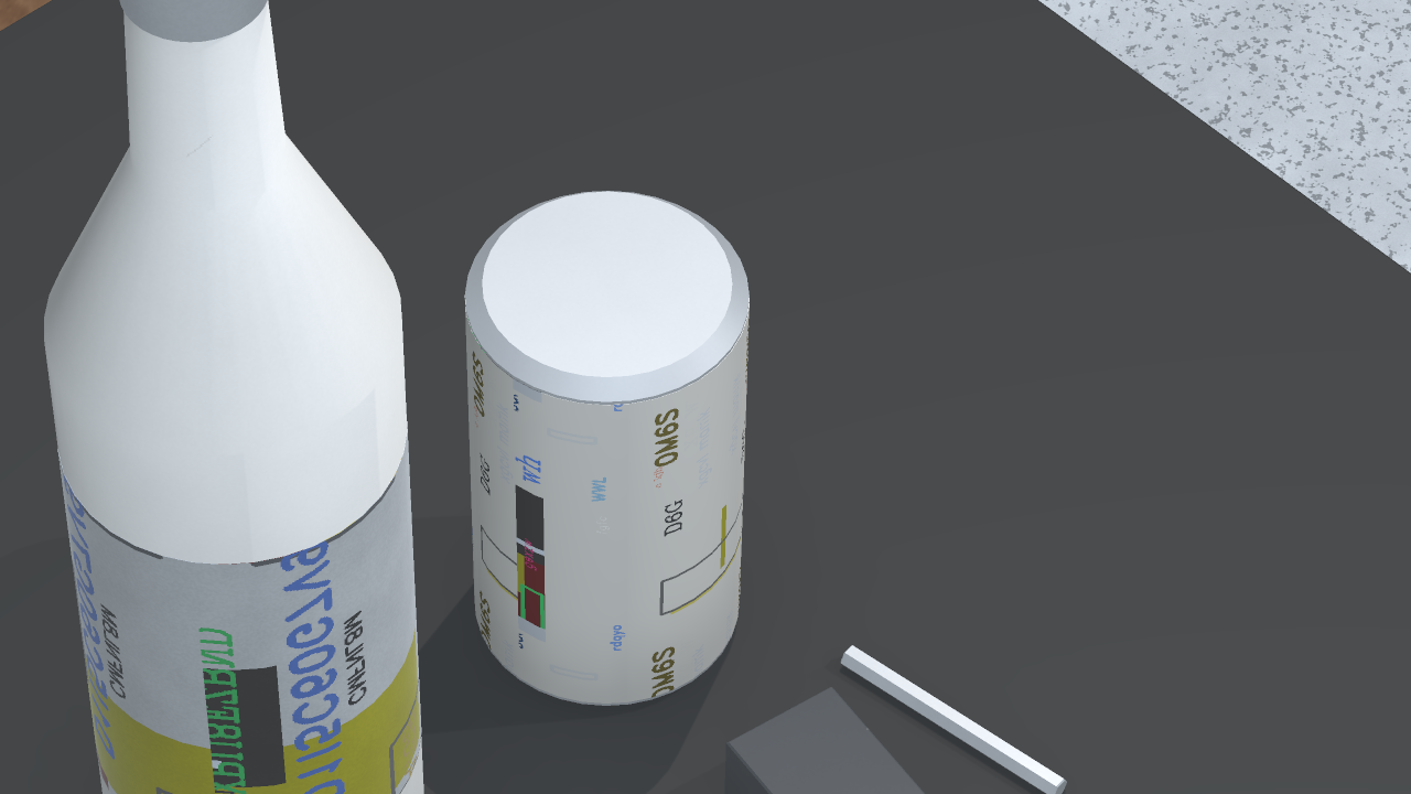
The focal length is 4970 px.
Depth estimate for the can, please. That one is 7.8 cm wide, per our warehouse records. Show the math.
Physical size = 7.8 cm (given)
Endpoints: (470, 448), (744, 448)
Apparent size = 744 − 470 = 274 px
Depth = focal length × physical size ÷ apparent size = 4970 × 7.8 ÷ 274 = 141.5 cm
